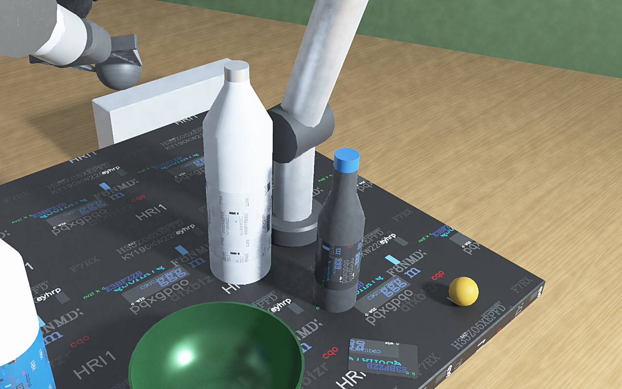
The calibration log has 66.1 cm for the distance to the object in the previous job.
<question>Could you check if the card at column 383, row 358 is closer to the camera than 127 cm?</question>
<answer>yes</answer>
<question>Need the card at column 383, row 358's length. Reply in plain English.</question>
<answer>Looks like 8.5 cm.</answer>
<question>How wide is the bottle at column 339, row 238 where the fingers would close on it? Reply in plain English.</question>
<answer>It measures about 5.8 cm.</answer>
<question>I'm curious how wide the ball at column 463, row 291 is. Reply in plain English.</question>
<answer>My estimate is 3.9 cm.</answer>
